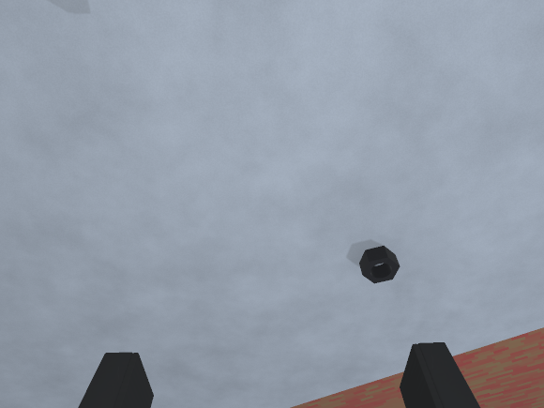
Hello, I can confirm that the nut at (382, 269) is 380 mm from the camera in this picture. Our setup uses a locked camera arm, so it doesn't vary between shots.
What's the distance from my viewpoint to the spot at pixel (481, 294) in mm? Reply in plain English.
Depth: 414 mm.
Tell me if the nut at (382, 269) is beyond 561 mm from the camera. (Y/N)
N
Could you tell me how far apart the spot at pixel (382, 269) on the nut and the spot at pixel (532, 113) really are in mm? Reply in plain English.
It comes to 191 mm.
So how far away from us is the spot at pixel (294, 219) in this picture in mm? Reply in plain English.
The camera is 350 mm from the spot at pixel (294, 219).
